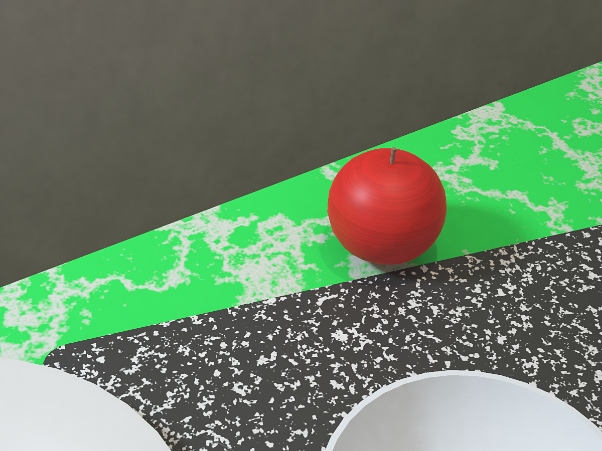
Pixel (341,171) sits 51.8 cm from the camera.
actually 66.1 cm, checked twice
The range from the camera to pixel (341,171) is 66.1 cm.
